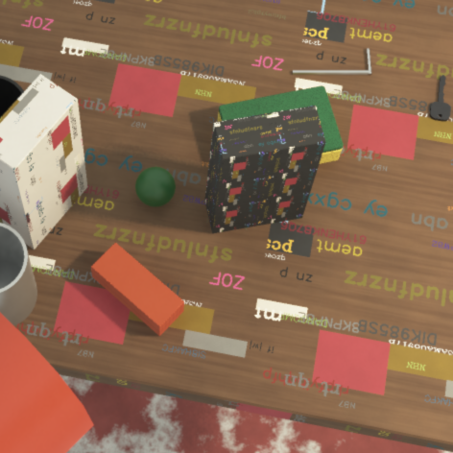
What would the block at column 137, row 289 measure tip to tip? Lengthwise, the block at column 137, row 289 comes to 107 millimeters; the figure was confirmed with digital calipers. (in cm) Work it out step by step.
Real size: about 10.7 cm (as stated)
So the length is 10.7 cm.
